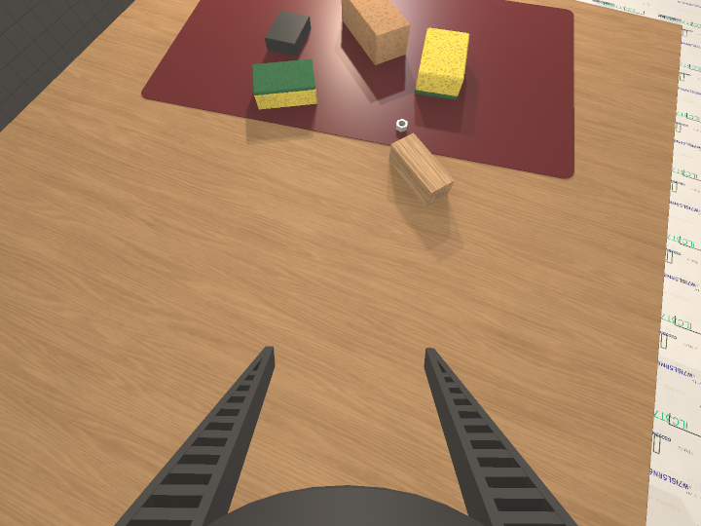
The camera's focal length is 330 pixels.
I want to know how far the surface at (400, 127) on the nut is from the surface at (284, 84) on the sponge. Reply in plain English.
About 7.3 inches apart.

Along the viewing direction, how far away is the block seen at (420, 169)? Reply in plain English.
Approximately 17.3 inches.

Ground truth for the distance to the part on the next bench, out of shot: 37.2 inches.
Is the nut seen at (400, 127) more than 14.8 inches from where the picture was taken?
Yes

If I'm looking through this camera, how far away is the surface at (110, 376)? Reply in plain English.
The surface at (110, 376) sits about 14.9 inches away.

